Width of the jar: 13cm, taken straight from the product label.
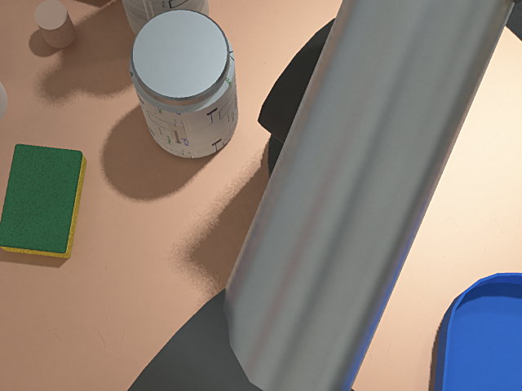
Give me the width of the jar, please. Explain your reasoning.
Physical size ≈ 13.0 cm (given)
Answer: 13.0 cm
